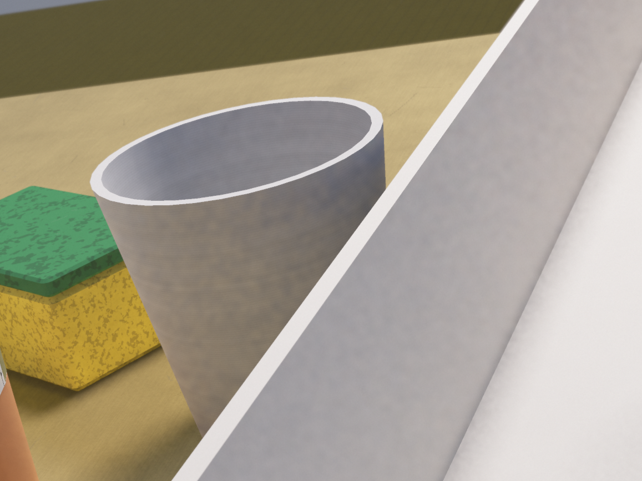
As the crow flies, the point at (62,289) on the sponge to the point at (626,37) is 28 cm.
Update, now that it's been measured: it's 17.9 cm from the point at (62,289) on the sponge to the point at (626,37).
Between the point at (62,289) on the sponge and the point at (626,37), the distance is 17.9 cm.
